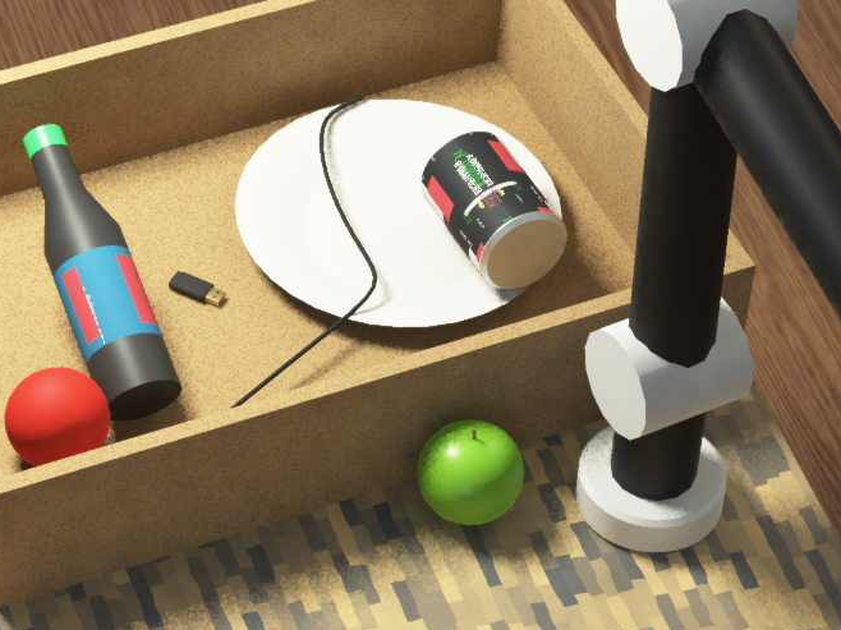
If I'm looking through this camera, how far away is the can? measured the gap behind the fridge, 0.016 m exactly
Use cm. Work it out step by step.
Real size ≈ 12.6 cm
Edge pixels: (444, 145), (543, 276)
Apparent size = √((543 - 444)² + (276 - 145)²) = 164 px
Focal length ≈ 4280 px
Distance from the camera = focal length × real size / apparent size = 4280 × 12.6 / 164 = 328.8 cm
